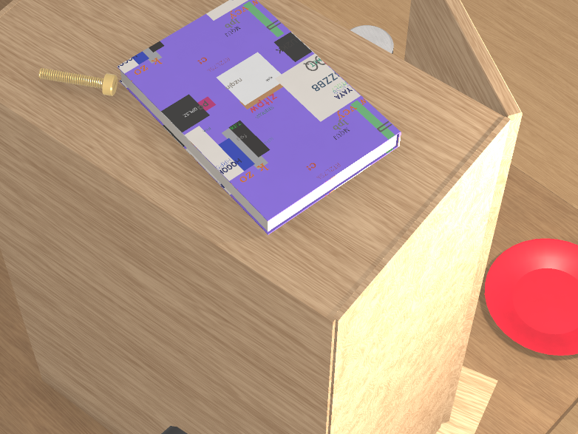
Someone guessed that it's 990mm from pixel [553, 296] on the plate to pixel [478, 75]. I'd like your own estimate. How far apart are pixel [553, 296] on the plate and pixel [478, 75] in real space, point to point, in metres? 0.641 m
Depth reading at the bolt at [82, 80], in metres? 1.161 m
